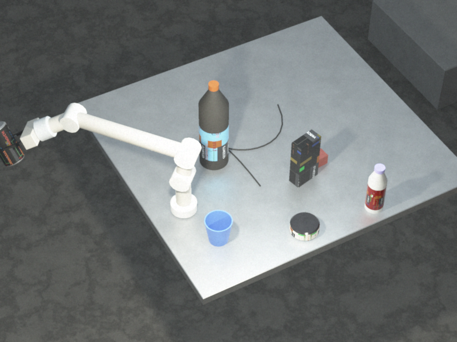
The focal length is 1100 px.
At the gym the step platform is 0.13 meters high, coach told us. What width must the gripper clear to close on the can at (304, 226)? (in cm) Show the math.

Distance ≈ 311.6 cm
Edge pixels: (289, 226), (319, 226)
Apparent size = 319 - 289 = 30 px
Physical size = distance * apparent size / focal length = 311.6 * 30 / 1100 = 8.5 cm
